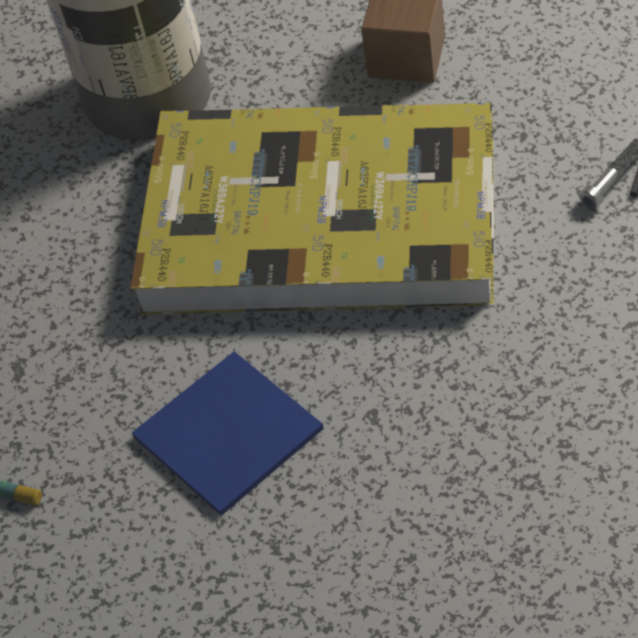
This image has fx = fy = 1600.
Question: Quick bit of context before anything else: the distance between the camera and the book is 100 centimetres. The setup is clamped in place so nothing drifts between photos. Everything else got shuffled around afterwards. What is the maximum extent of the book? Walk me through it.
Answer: Distance from the camera ≈ 100.0 cm (given)
Endpoints: (143, 213), (492, 204)
Size in pixels = √((492 - 143)² + (213 - 204)²) = 349 px
True size = distance from the camera × size in pixels / focal length = 100.0 × 349 / 1600 = 21.8 cm
